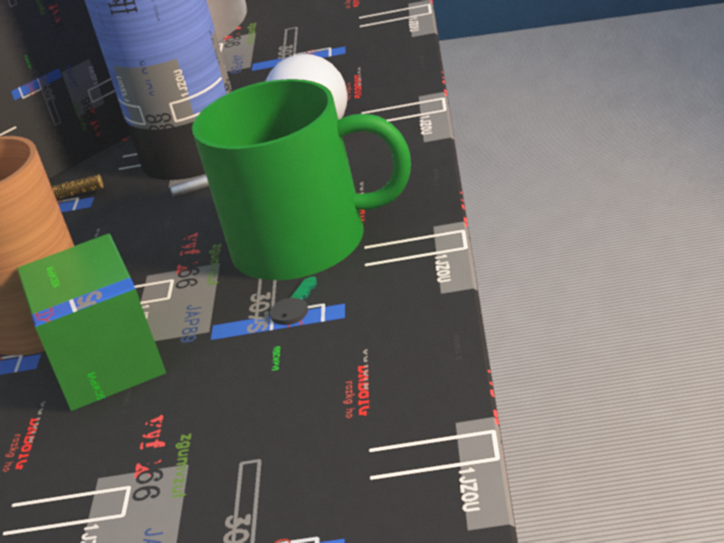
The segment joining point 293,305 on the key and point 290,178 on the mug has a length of 70 mm.
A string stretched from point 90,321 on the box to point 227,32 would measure 473 mm.
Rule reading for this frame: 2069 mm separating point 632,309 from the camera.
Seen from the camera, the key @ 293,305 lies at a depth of 668 mm.
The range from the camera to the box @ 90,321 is 613 mm.
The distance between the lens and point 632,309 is 2069 mm.
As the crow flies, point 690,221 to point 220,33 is 1437 mm.
